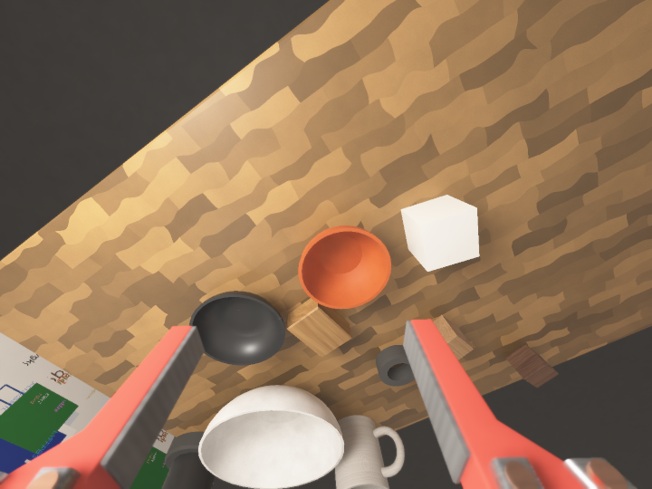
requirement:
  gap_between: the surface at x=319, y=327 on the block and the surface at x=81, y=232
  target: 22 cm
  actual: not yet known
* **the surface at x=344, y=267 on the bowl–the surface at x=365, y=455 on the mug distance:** 26.7 cm
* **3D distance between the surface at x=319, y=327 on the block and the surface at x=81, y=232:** 24.3 cm
